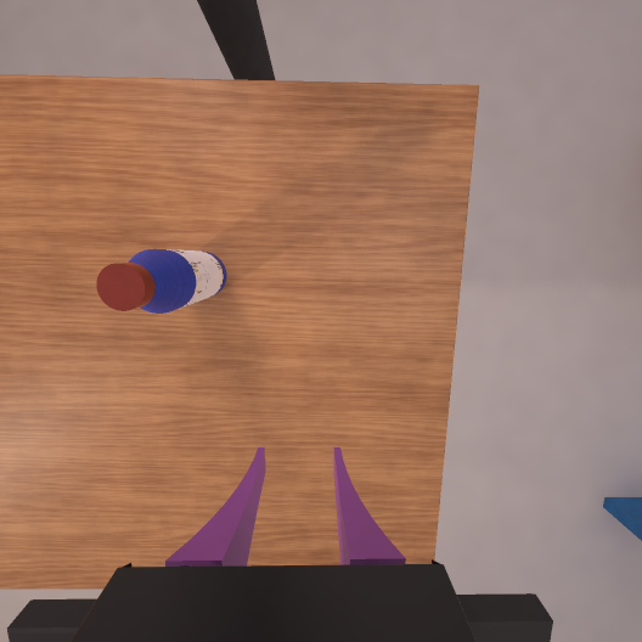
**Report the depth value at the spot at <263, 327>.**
The spot at <263, 327> sits about 37.7 centimeters away.

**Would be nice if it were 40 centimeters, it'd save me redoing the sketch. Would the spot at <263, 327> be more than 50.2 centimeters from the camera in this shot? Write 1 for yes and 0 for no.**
0

